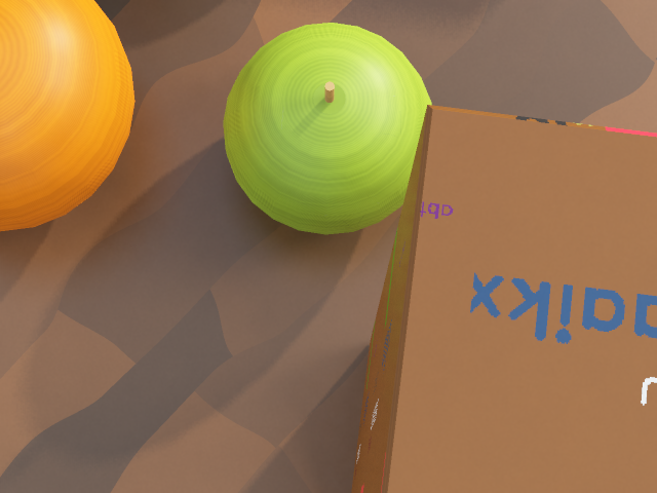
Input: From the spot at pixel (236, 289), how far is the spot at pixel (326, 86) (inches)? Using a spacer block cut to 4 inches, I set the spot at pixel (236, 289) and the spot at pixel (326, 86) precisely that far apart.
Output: 4 inches
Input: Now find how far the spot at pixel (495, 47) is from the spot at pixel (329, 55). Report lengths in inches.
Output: 3.8 inches
